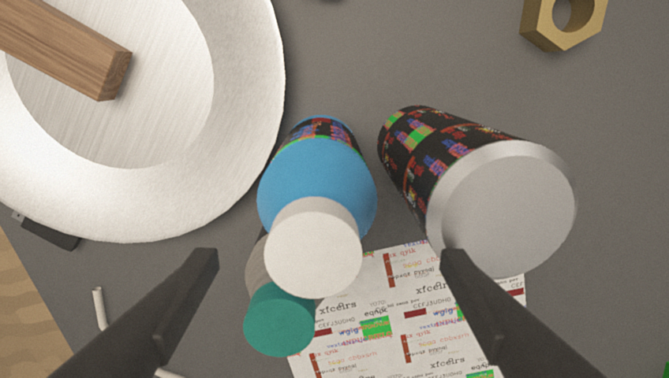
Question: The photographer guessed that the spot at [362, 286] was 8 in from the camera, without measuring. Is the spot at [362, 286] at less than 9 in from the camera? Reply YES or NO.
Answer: NO

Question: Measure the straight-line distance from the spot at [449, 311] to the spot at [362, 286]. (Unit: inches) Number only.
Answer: 3.1

